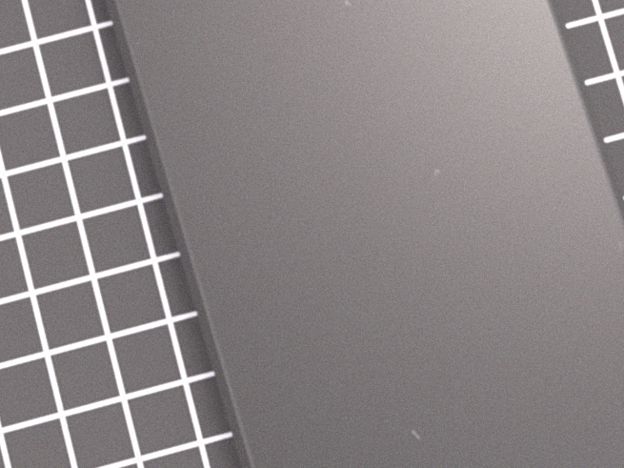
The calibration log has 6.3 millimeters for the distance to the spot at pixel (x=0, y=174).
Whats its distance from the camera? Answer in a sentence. I think there's been a mix-up: it looks like 318 millimeters, not 6.3 millimeters.
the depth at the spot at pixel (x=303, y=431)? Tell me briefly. 301 millimeters or so.
